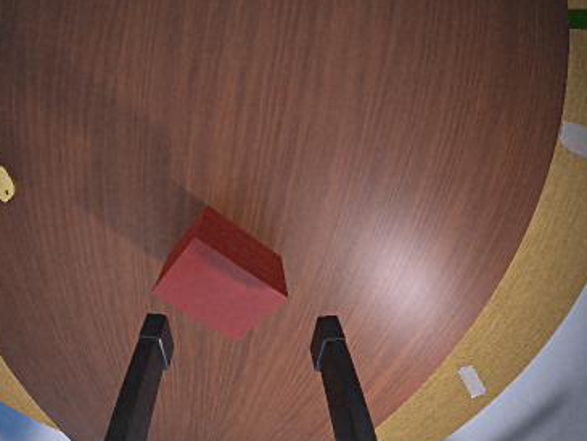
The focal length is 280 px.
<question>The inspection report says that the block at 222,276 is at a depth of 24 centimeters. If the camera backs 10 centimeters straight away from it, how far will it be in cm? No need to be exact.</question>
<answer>That comes to 34 centimeters.</answer>
